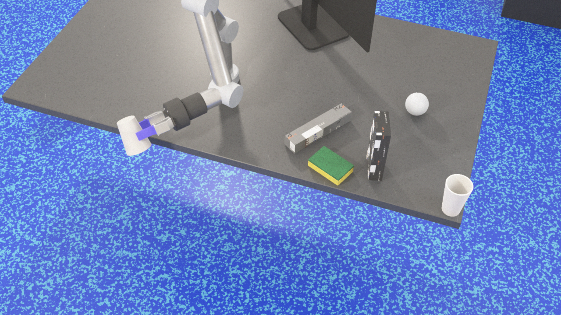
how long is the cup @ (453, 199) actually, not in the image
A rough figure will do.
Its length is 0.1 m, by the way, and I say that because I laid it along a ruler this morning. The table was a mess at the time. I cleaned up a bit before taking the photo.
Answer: 0.1 m.
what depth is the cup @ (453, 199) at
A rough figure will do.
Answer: It's 1.5 m away.
